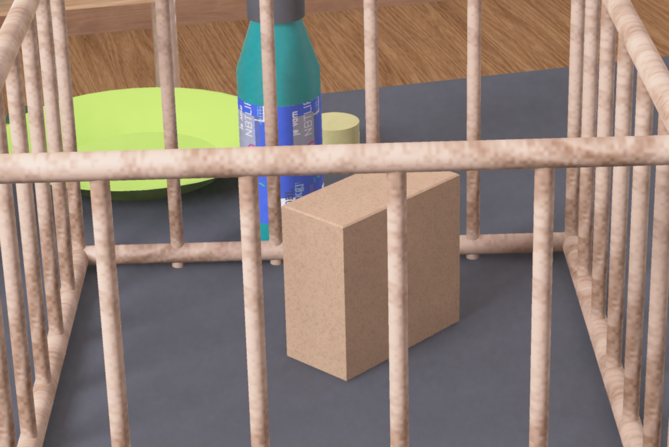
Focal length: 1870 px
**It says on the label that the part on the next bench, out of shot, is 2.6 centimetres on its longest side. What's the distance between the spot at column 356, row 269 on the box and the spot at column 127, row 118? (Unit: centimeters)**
Approximately 35 centimetres.

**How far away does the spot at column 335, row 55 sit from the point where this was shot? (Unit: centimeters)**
I'd say 419 centimetres.

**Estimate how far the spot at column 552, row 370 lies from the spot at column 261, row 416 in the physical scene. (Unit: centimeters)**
It's about 22 centimetres.

